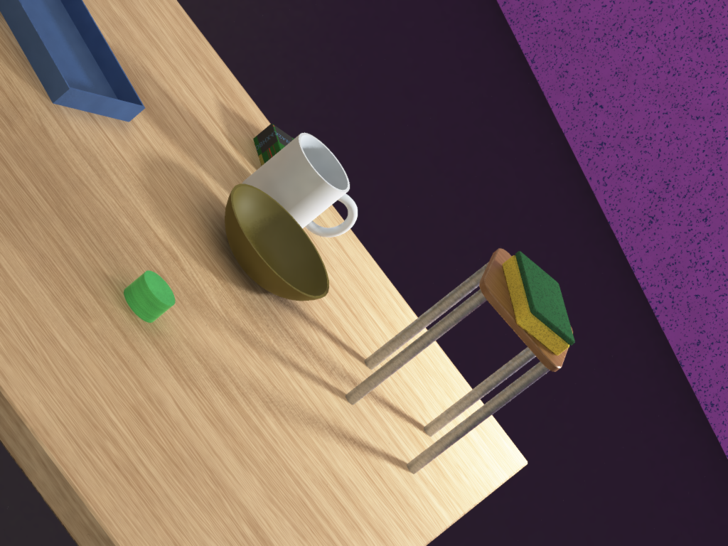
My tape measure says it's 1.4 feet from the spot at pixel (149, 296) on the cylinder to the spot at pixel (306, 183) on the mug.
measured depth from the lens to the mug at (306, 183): 10.7 feet
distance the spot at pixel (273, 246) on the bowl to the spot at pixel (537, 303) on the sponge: 1.1 feet
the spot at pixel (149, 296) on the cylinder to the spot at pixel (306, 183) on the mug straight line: 1.4 feet
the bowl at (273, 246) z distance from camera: 10.6 feet
